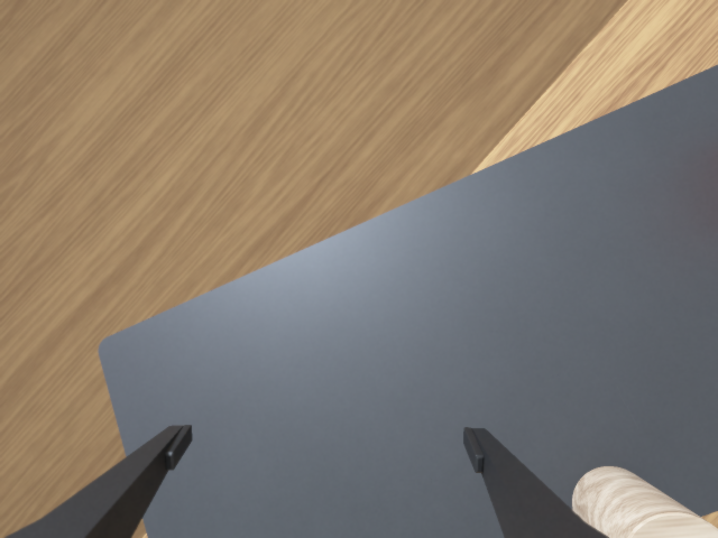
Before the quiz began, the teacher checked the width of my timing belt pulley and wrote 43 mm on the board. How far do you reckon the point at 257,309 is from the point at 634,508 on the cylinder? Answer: I'd say 215 mm.
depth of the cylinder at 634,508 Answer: The camera is 199 mm from the cylinder at 634,508.
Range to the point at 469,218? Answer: 302 mm.
